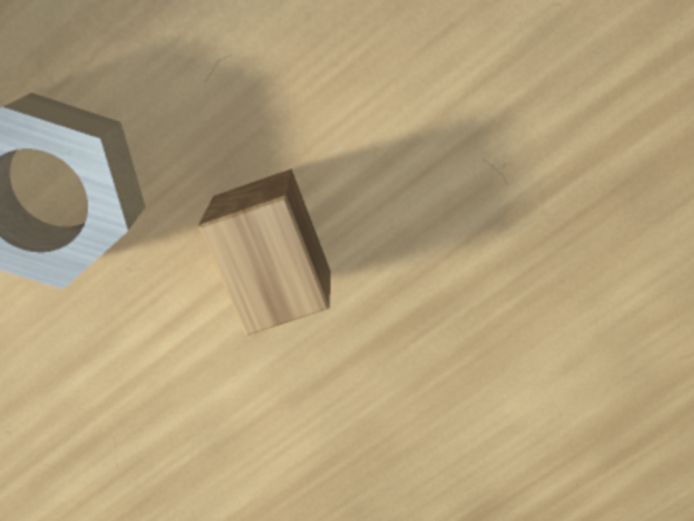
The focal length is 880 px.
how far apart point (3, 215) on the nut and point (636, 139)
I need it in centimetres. 15.7
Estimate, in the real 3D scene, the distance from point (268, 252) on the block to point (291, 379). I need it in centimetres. 5.3
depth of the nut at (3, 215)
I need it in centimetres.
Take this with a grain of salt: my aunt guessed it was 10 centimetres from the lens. 21.6
